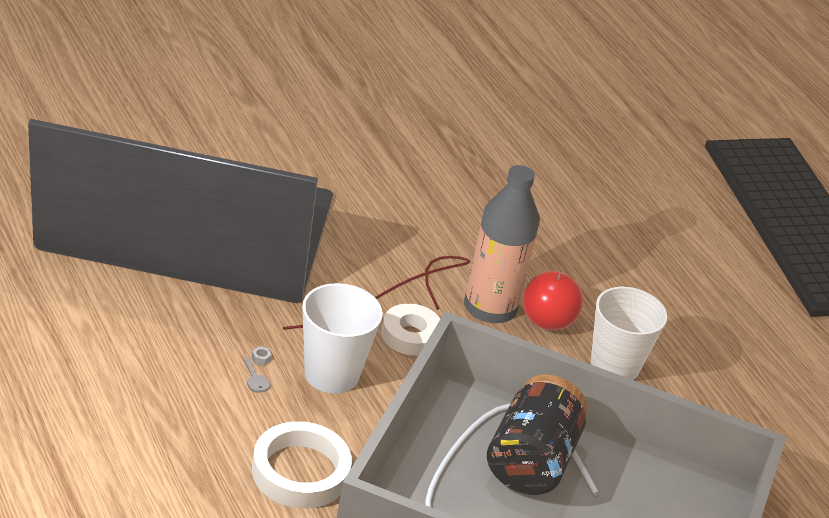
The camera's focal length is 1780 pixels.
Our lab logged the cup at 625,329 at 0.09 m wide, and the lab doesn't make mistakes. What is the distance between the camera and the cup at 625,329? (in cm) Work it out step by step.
Actual size ≈ 9.0 cm (as stated)
Edges: (594, 319), (655, 341)
Size in the image = sqrt((655 - 594)^2 + (341 - 319)^2) = 65 px
Depth = focal length * actual size / size in the image = 1780 * 9.0 / 65 = 246.5 cm
